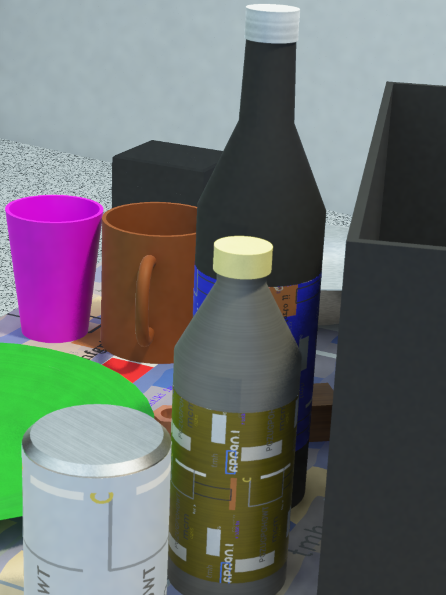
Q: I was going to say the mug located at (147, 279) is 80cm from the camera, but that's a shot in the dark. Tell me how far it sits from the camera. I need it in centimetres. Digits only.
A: 92
